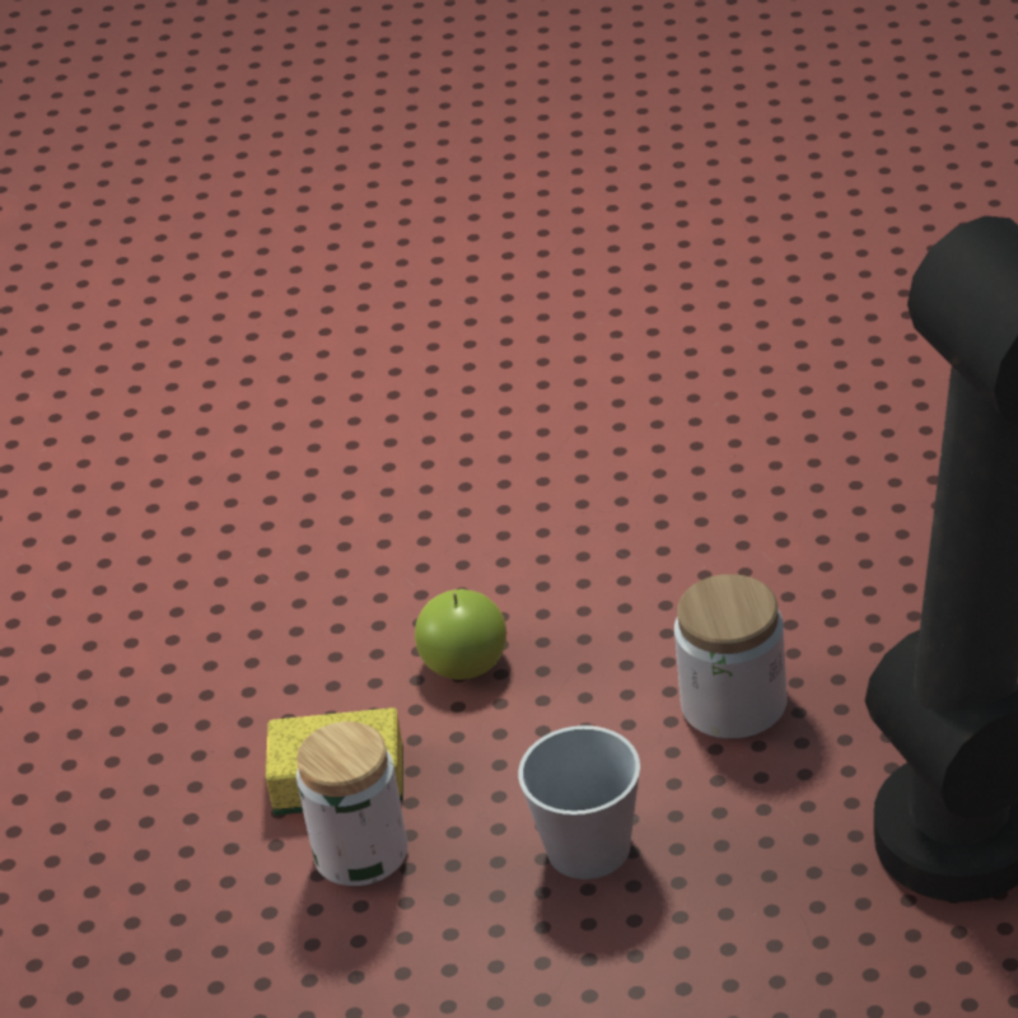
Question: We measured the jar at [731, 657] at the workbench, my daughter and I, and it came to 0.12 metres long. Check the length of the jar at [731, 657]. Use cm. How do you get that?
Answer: Actual span ≈ 12.0 cm (given)
Answer: 12.0 cm
